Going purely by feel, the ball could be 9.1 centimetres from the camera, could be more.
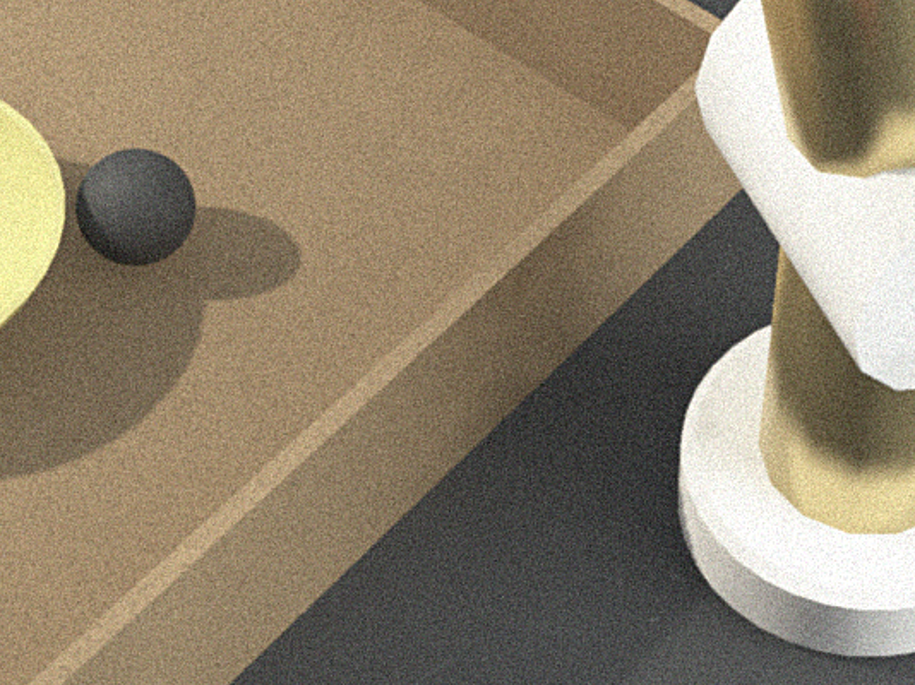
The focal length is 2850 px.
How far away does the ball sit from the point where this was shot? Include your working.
True size ~ 3.9 cm
Edge pixels: (76, 207), (194, 207)
Size in the image = 194 - 76 = 118 px
Depth = focal length * true size / size in the image = 2850 * 3.9 / 118 = 94.2 cm
